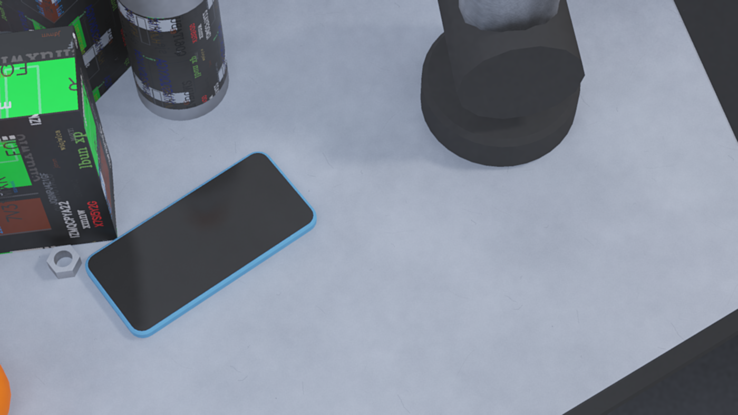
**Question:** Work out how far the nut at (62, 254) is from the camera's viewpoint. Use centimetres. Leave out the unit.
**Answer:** 109.6

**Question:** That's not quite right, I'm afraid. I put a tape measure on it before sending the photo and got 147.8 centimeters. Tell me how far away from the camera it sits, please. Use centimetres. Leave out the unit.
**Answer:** 147.8

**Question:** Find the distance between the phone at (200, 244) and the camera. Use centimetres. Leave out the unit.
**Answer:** 147.8

